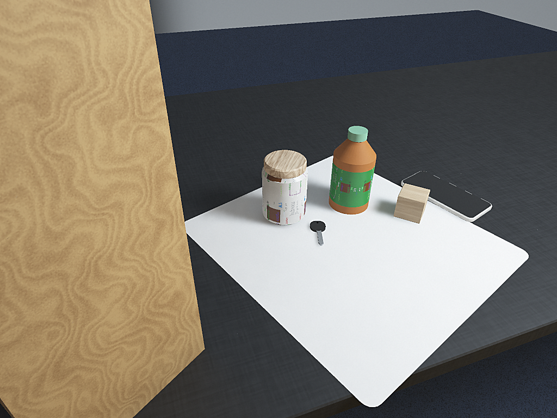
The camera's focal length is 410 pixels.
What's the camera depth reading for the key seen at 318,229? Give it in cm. 65
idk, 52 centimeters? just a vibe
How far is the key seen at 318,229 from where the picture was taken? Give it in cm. 65
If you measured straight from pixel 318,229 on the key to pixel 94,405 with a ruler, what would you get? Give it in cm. 39
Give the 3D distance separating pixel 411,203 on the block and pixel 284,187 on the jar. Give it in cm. 21
